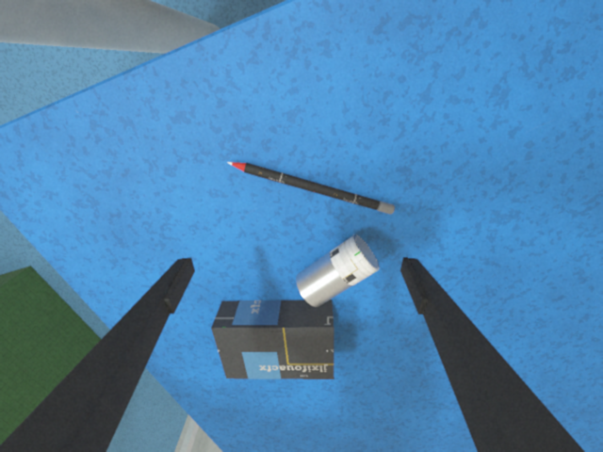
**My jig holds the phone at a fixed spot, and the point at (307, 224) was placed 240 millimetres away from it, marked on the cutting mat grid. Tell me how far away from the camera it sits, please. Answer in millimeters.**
According to the information above, 240 millimetres.

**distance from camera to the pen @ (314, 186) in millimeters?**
216 millimetres from the camera.

